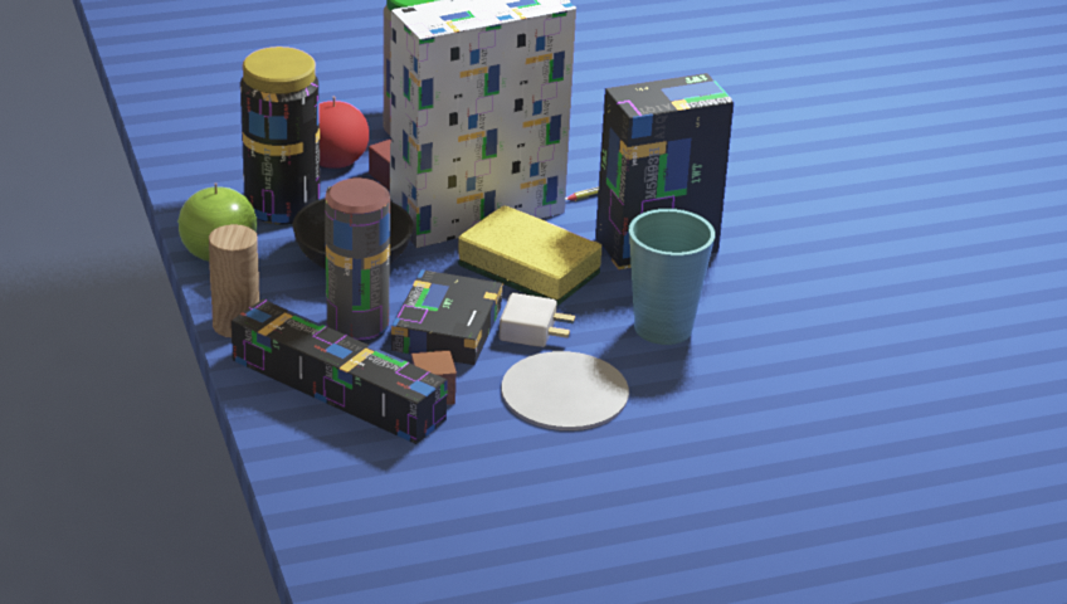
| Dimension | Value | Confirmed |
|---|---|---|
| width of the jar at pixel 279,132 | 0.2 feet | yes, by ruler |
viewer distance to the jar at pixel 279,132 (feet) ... 5.9
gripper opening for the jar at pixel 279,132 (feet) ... 0.2
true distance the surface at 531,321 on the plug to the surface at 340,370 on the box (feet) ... 0.5
